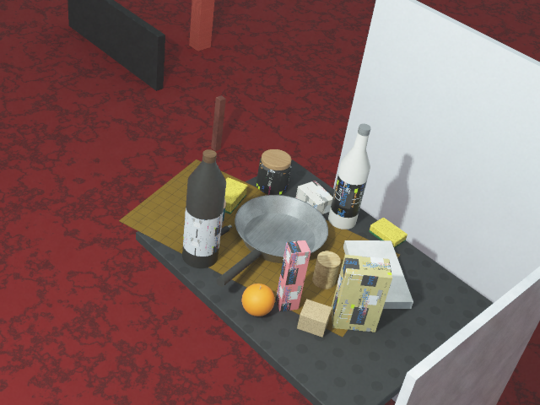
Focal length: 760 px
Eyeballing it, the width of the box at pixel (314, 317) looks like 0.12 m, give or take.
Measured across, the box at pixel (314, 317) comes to 0.06 m.
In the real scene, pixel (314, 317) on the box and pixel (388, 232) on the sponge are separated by 0.41 m, point to point.
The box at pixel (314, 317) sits 1.7 m from the camera.
